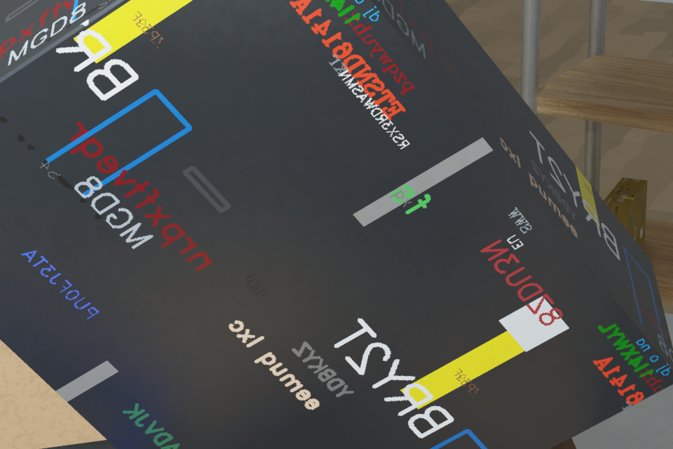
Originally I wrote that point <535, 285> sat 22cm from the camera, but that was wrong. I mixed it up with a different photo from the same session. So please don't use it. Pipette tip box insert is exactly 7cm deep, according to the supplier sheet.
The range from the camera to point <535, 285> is 57.8cm.
